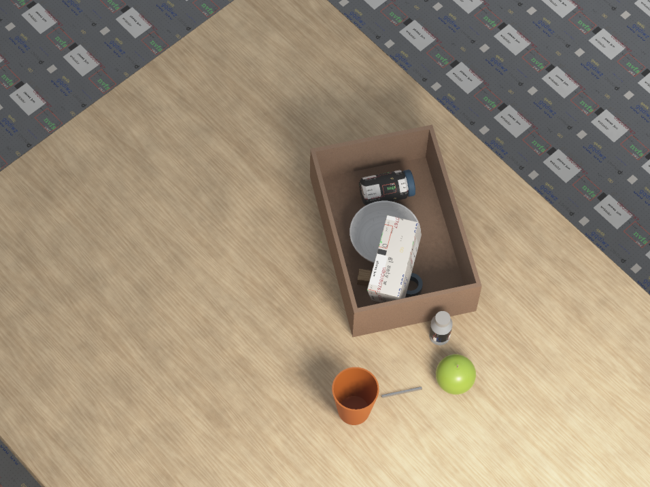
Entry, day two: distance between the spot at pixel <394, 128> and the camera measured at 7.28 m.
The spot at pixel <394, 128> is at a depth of 7.28 m.
